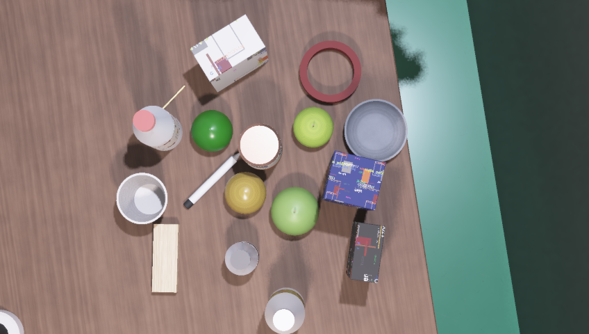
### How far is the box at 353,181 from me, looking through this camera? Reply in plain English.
Close to 1.58 metres.

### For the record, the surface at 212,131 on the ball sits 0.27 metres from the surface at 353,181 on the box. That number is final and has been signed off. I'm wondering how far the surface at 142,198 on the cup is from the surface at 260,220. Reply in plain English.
I get 0.2 metres.

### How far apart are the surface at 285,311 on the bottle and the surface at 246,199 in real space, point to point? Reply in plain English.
Straight line: 0.24 metres.

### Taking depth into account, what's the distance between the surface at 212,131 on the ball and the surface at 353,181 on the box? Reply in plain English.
Based on your figure, 0.27 metres.

